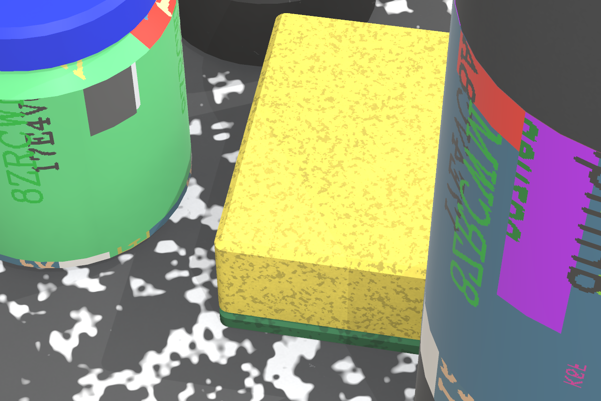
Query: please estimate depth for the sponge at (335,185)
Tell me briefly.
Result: Maybe 414 mm.
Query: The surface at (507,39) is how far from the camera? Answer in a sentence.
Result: That's 264 mm.
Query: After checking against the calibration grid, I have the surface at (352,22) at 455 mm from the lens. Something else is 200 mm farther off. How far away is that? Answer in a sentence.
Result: Going by the figure you gave, it's 655 mm.
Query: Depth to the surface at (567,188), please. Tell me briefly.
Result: 275 mm from the camera.
